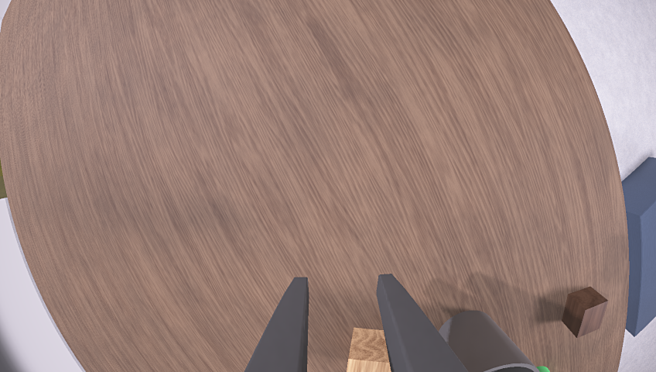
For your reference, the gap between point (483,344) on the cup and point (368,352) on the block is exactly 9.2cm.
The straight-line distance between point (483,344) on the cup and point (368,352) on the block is 9.2cm.
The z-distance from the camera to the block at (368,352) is 19.7cm.
